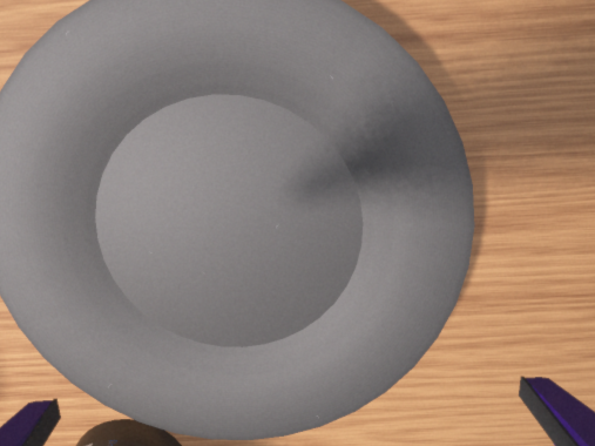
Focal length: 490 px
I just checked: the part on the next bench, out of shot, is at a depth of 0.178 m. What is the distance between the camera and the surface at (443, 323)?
0.222 m
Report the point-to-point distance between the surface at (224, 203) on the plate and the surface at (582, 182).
0.16 m
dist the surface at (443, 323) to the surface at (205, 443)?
0.144 m
